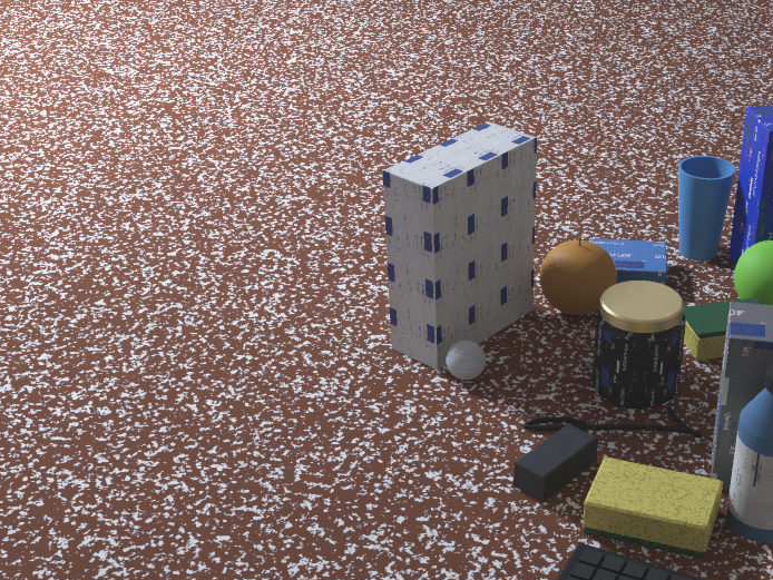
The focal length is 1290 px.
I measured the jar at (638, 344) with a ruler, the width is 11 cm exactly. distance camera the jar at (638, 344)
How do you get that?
Physical size = 11.0 cm (your figure)
Edges: (595, 341), (682, 347)
Size in pixels = √((682 − 595)² + (347 − 341)²) = 87 px
Distance = focal length × physical size ÷ size in pixels = 1290 × 11.0 ÷ 87 = 163.1 cm
